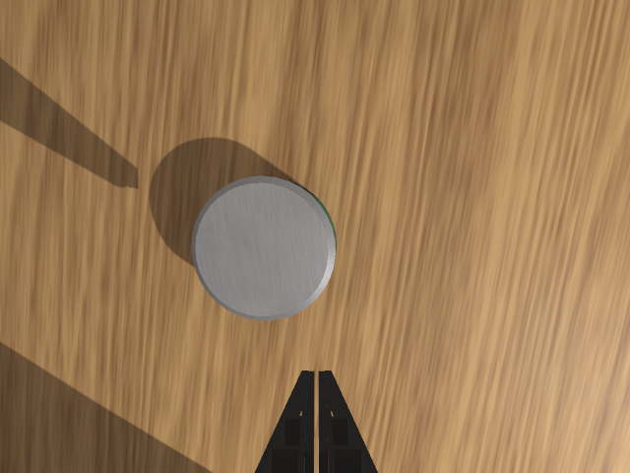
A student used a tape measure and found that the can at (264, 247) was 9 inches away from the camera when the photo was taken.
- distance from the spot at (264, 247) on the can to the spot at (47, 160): 7.5 inches
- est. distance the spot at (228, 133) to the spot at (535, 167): 8.5 inches
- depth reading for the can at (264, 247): 9 inches
